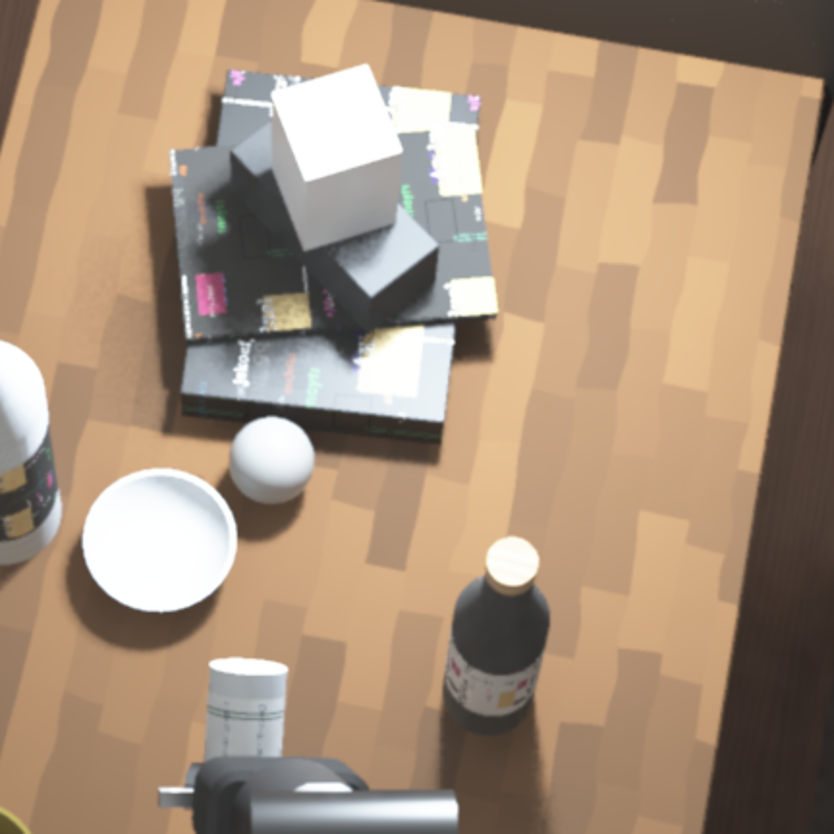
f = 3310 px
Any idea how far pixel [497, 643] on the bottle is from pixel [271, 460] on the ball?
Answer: about 0.24 metres
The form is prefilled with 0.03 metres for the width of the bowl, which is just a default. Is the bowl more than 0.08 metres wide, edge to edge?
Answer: yes
